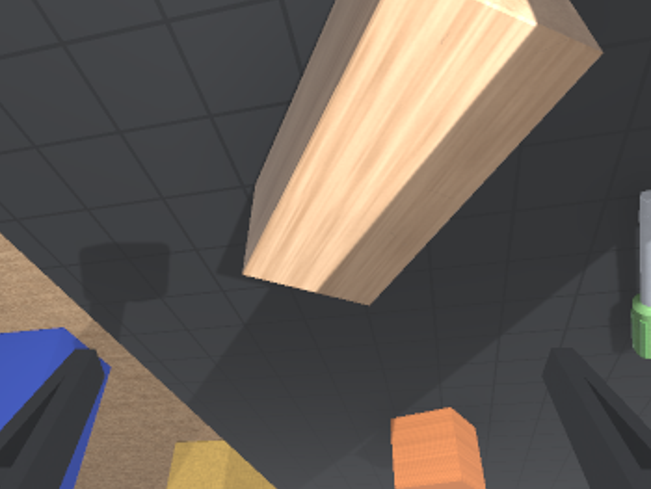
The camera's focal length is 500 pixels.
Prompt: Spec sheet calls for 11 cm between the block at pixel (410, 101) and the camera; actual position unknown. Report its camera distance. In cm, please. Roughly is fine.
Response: The range from the camera to the block at pixel (410, 101) is 12 cm.

